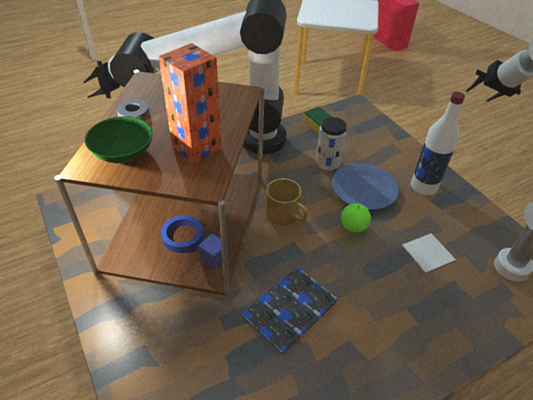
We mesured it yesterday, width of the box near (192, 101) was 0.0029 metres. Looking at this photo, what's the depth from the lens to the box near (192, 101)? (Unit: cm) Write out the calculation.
0.0029 metres can't be right, so I'll go by the picture.
Actual span: about 9.7 cm
Opposite edges: (166, 106), (218, 99)
Apparent span = sqrt((218 - 166)^2 + (106 - 99)^2) = 52 px
Focal length: about 460 px
Depth = focal length * actual span / apparent span = 460 * 9.7 / 52 = 85.8 cm
